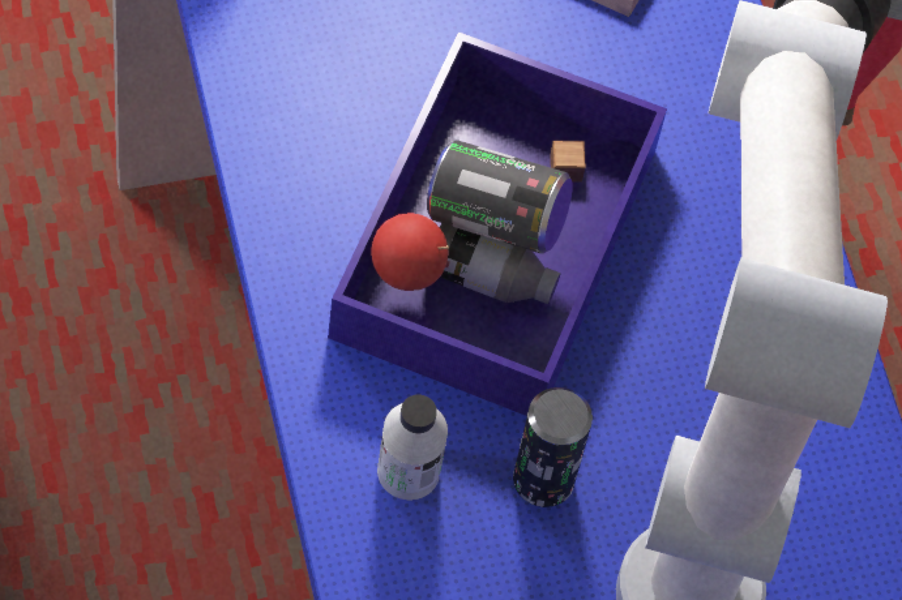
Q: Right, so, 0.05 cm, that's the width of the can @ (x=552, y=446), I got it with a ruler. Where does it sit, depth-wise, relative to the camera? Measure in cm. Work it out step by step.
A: 0.05 cm can't be right, so I'll go by the picture.
Physical span ≈ 5.2 cm
Endpoints: (522, 439), (583, 455)
Span in the image = √((583 − 522)² + (455 − 439)²) = 63 px
Focal length ≈ 3130 px
Distance from the camera = focal length × physical span ÷ span in the image = 3130 × 5.2 ÷ 63 = 258.3 cm
